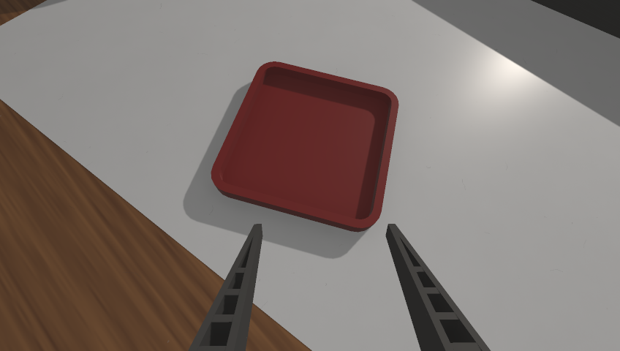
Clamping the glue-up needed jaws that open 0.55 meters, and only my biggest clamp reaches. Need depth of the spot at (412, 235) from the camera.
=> 0.188 meters.
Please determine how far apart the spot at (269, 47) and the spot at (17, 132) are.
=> 0.203 meters.
